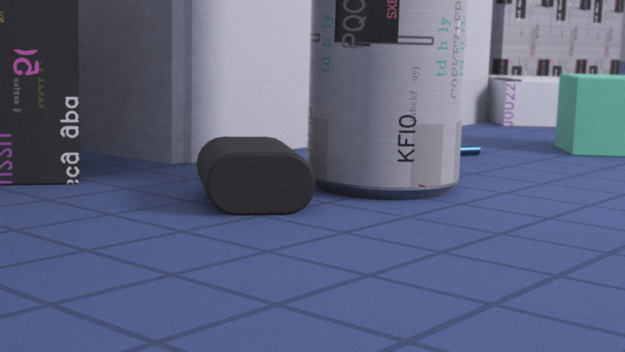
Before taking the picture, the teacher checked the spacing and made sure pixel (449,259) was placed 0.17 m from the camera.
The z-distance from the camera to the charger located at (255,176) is 0.204 m.
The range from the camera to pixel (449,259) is 0.17 m.
